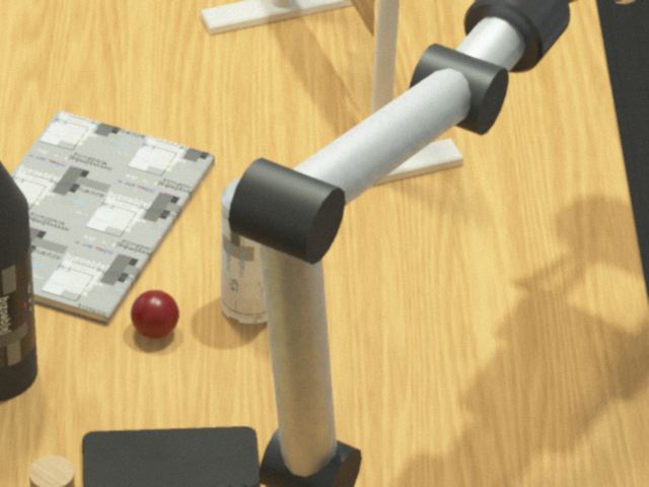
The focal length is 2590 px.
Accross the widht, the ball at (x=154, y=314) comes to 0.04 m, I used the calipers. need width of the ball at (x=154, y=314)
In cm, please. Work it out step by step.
Physical size = 4.0 cm (your figure)
Answer: 4.0 cm
